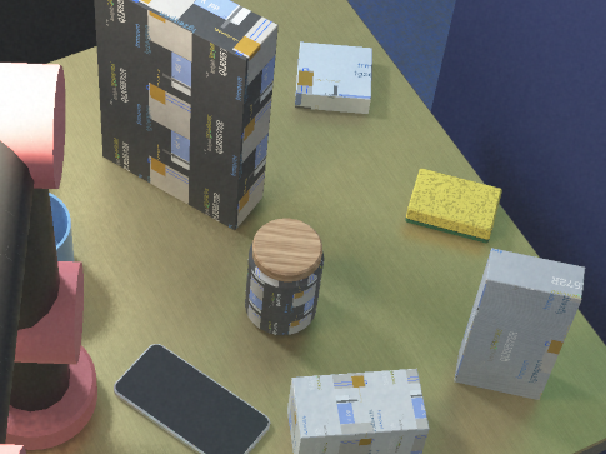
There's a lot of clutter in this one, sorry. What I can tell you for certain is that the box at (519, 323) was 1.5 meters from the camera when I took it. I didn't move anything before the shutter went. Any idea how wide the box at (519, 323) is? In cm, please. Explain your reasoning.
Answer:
Depth ≈ 150.0 cm (from the question)
Opposite edges: (473, 310), (563, 338)
Apparent size = √((563 - 473)² + (338 - 310)²) = 94 px
Focal length ≈ 1490 px
Physical size = depth × apparent size / focal length = 150.0 × 94 / 1490 = 9.5 cm
